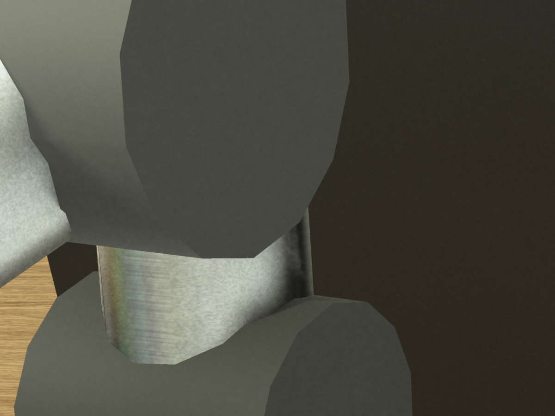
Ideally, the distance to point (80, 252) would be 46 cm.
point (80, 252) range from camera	147.9 cm
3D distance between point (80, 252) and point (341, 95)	86 cm
